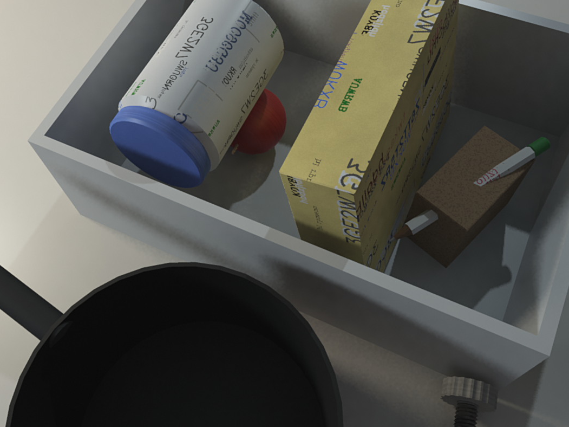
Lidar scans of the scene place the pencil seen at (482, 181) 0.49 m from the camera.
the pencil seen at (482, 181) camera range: 0.49 m.
